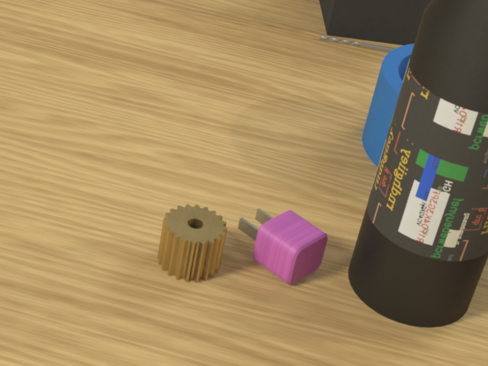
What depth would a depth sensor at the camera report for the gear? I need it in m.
Approx. 0.468 meters
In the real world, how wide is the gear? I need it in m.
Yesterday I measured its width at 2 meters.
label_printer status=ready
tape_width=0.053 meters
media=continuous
2 meters can't be right. It looks like about 0.029 meters.
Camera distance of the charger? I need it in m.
Approx. 0.48 meters
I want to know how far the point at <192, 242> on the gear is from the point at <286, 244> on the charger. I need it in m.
Approx. 0.045 meters
